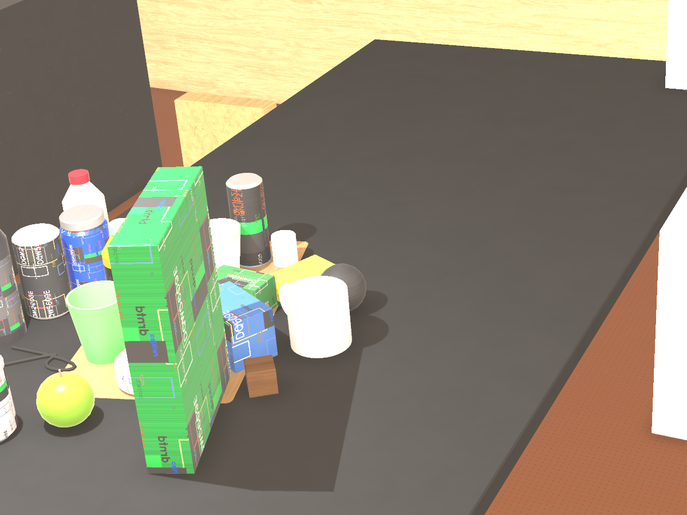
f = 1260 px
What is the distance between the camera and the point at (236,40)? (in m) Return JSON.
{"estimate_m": 4.8}

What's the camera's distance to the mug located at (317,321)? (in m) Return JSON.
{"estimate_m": 1.6}

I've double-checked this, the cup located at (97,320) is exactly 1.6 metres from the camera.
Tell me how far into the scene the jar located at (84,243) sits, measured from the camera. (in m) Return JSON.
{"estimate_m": 1.8}

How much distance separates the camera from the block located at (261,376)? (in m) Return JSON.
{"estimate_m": 1.5}

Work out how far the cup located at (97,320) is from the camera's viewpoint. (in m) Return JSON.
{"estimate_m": 1.6}

